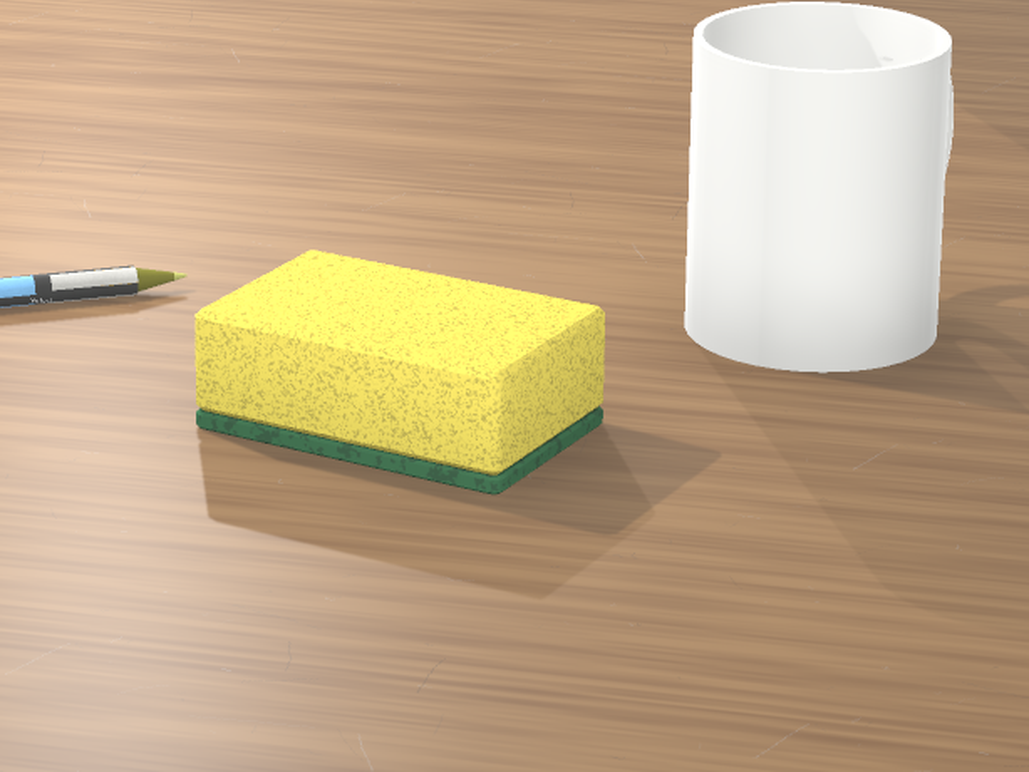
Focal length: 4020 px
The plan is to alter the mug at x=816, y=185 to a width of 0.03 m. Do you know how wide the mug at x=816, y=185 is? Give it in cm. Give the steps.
Distance from the camera ≈ 132.8 cm
Edges: (688, 182), (941, 190)
Size in the image = √((941 - 688)² + (190 - 182)²) = 253 px
Physical size = distance from the camera · size in the image / focal length = 132.8 · 253 / 4020 = 8.4 cm
